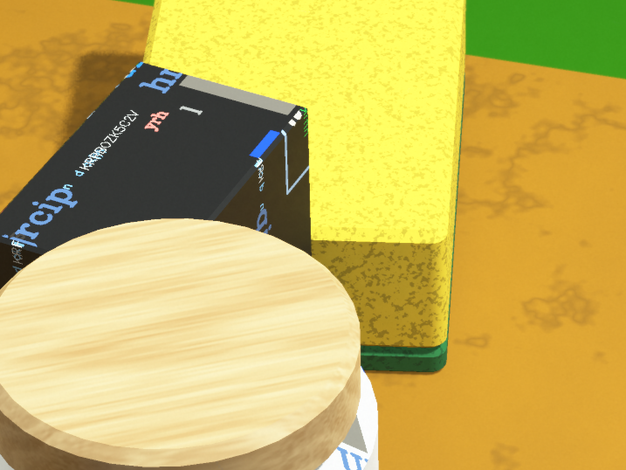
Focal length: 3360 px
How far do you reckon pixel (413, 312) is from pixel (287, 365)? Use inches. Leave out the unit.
6.3
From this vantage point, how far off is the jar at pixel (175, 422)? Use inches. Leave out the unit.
21.2
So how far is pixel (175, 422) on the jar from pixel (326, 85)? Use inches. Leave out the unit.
8.2
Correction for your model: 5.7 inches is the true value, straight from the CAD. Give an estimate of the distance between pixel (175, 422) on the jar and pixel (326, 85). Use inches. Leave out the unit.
5.7
